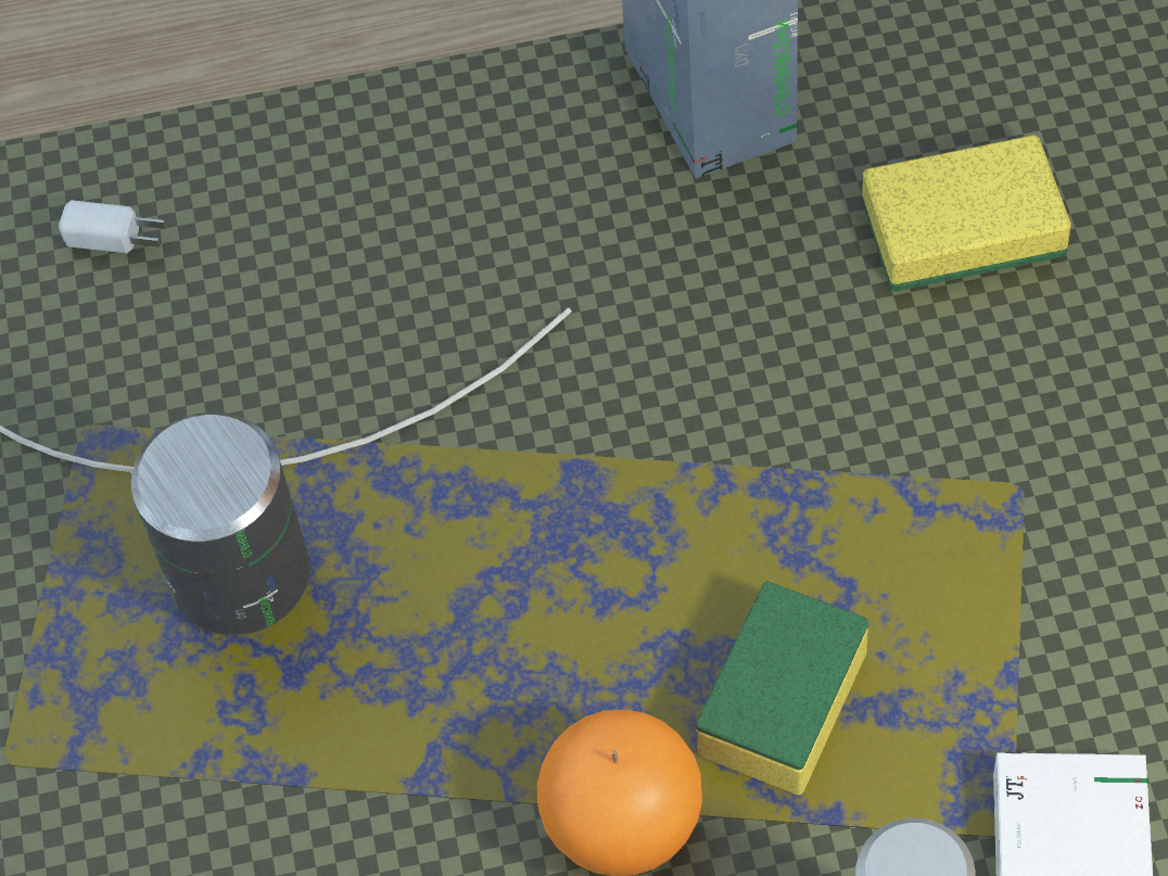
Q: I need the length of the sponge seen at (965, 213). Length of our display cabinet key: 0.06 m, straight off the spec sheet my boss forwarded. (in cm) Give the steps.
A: Distance from the camera ≈ 153.9 cm
Edges: (871, 232), (1058, 193)
Span in the image = √((1058 − 871)² + (232 − 193)²) = 191 px
Focal length ≈ 2770 px
Actual span = distance from the camera × span in the image / focal length = 153.9 × 191 / 2770 = 10.6 cm
